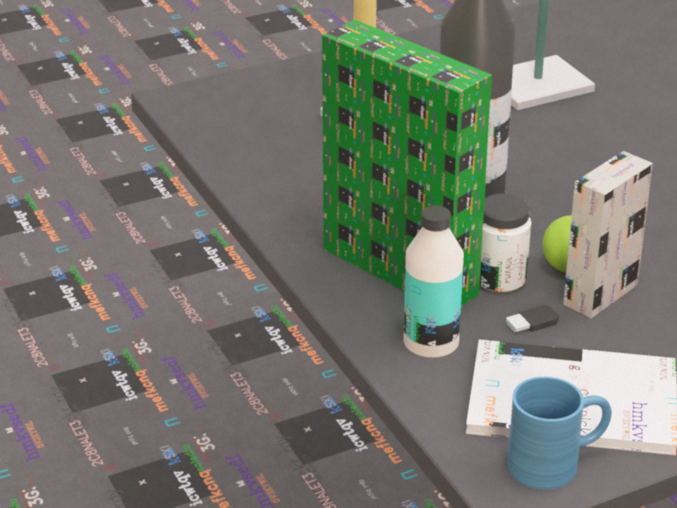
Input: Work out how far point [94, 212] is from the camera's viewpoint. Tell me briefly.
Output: I'd estimate 10.9 feet.
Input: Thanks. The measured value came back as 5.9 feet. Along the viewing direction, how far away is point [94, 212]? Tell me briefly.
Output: 5.9 feet from the camera.
